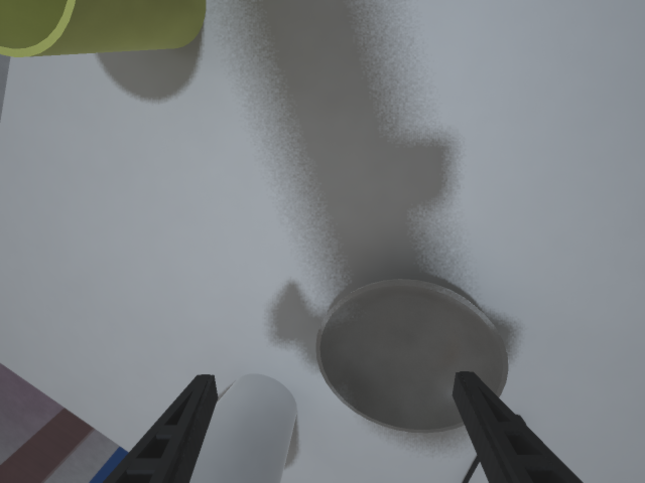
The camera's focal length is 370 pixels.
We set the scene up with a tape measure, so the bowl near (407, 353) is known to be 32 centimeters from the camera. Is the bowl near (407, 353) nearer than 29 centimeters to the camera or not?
no
